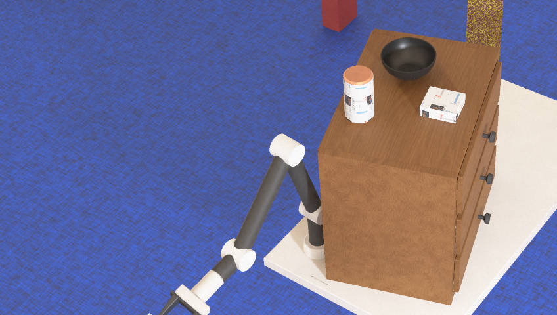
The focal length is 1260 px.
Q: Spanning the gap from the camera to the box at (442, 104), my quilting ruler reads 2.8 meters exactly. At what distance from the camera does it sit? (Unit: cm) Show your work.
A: Depth = 280.0 cm (from the question)
No estimate is needed, so the answer is 280.0 cm.
